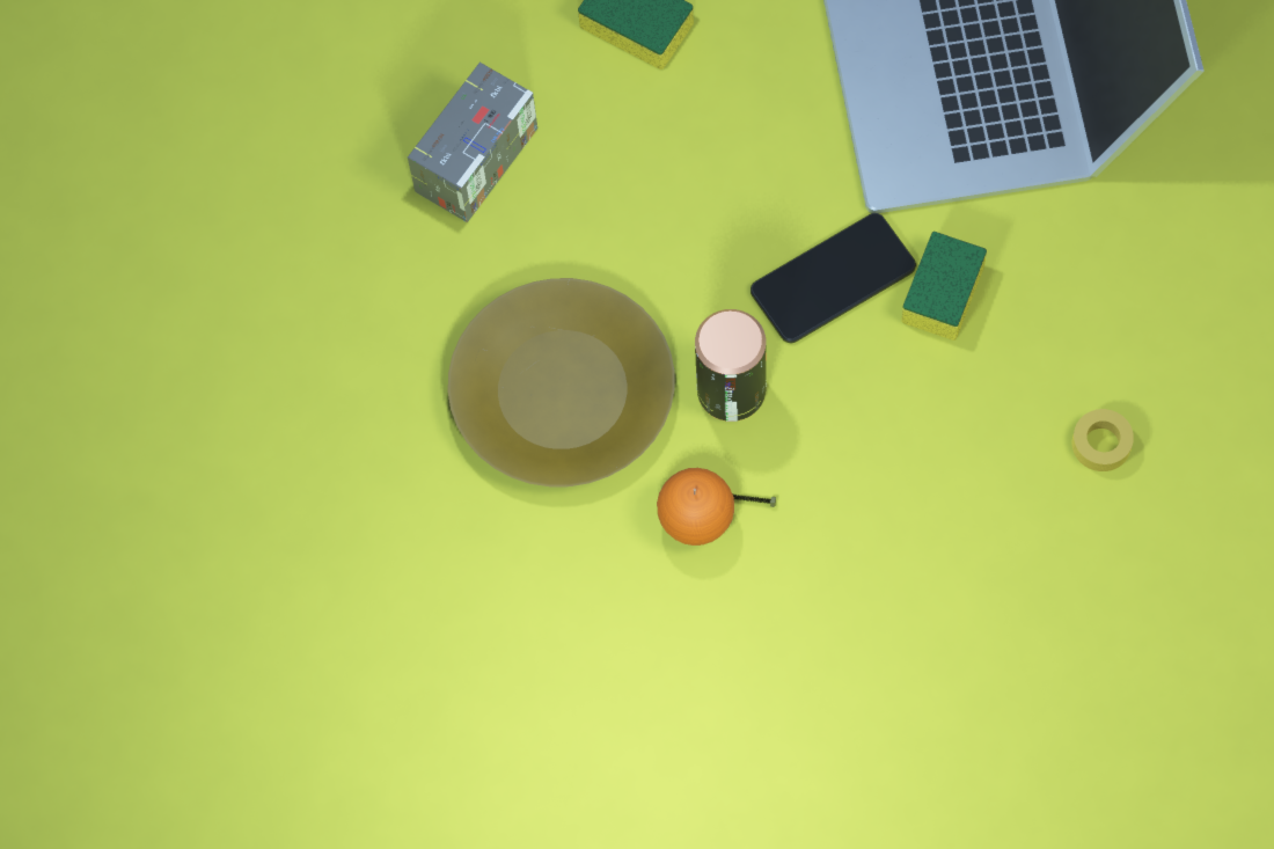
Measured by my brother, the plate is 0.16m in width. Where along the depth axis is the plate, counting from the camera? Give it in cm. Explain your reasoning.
Real size ≈ 16.0 cm (your figure)
Edge pixels: (448, 382), (673, 382)
Size in pixels = 673 - 448 = 225 px
Focal length ≈ 3170 px
Distance from the camera = focal length × real size / size in pixels = 3170 × 16.0 / 225 = 225.4 cm
